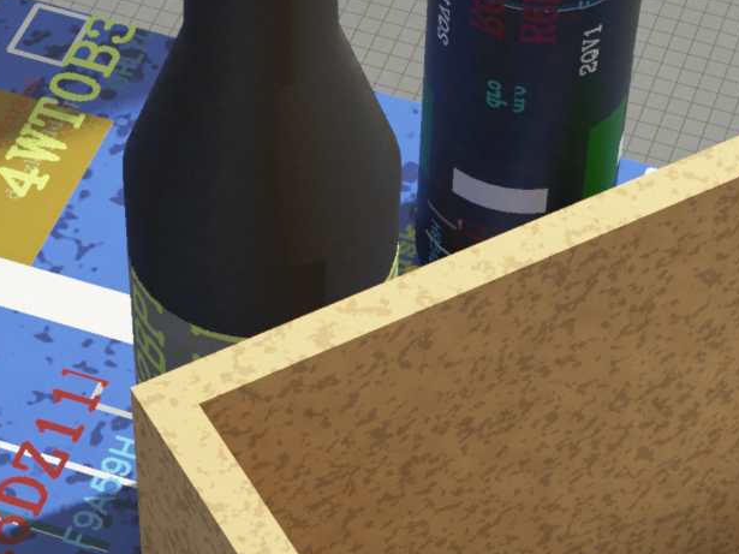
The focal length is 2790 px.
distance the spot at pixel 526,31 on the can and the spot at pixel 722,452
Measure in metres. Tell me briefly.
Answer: Looks like 0.151 m.
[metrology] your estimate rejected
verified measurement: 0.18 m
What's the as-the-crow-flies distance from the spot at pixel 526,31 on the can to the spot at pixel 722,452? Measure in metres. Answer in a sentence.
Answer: You said it's 0.18 m.
